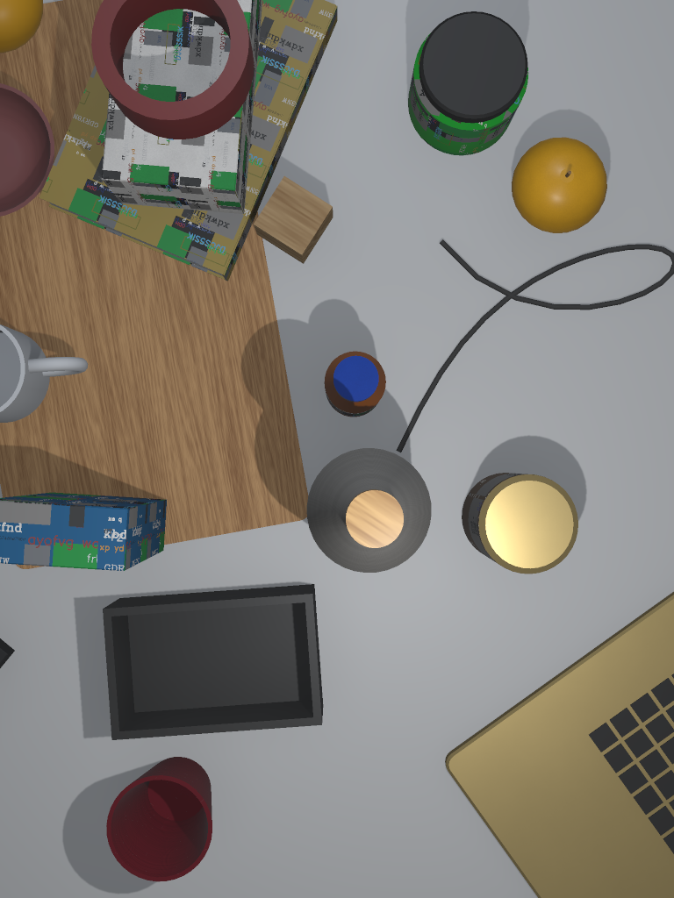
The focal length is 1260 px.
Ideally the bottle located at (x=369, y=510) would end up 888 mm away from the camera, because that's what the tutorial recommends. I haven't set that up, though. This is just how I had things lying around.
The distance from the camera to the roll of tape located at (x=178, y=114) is 793 mm.
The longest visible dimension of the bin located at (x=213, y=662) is 148 mm.
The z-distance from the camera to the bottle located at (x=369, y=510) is 652 mm.
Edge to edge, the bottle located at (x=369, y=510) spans 74 mm.
